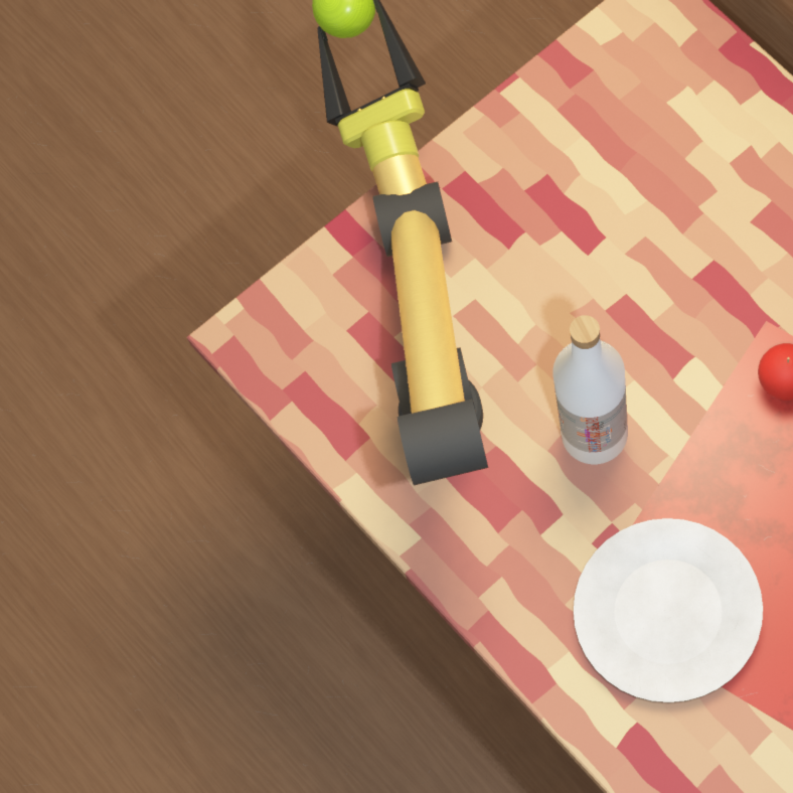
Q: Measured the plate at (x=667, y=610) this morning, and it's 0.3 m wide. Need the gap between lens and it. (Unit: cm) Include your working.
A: Actual span = 30.0 cm (given)
Edge pixels: (576, 587), (759, 633)
Span in pixels = sqrt((759 - 576)^2 + (633 - 587)^2) = 189 px
Focal length ≈ 2050 px
Distance = focal length * actual span / span in pixels = 2050 * 30.0 / 189 = 325.4 cm
